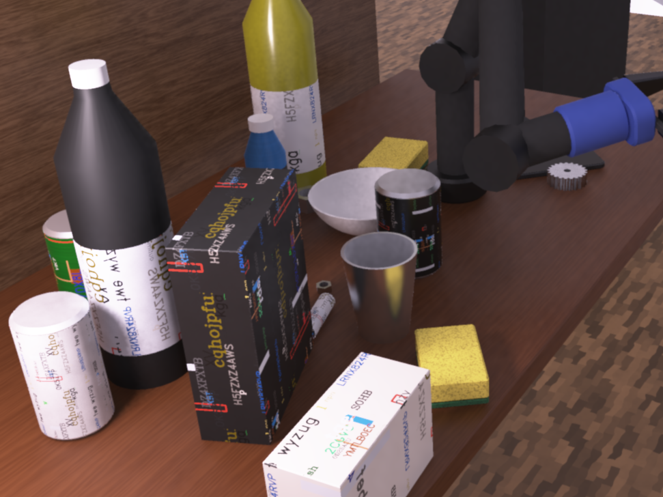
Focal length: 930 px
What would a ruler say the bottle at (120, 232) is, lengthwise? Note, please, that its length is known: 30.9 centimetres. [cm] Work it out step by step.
Real size ≈ 30.9 cm (given)
So the length is 30.9 cm.
